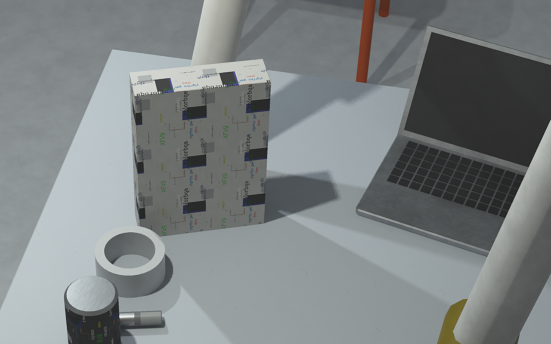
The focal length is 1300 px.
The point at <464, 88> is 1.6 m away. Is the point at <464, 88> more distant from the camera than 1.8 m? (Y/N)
N.

